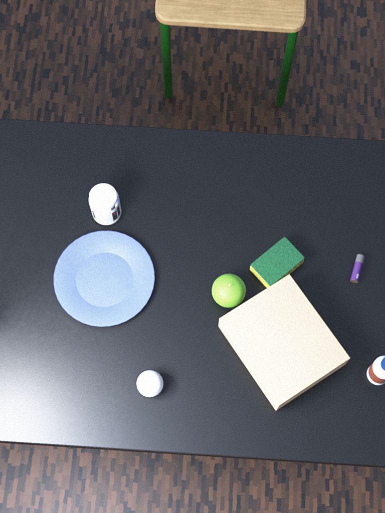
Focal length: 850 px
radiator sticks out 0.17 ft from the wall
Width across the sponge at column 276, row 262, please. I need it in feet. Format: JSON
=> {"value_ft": 0.2}
